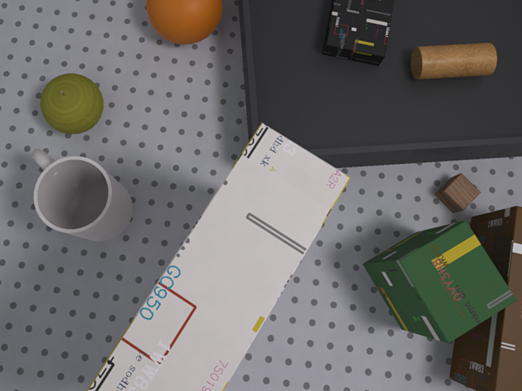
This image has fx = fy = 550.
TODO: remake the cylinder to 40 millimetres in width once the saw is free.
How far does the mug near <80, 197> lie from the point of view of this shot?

588 millimetres

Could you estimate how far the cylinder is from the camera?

600 millimetres

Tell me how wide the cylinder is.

35 millimetres

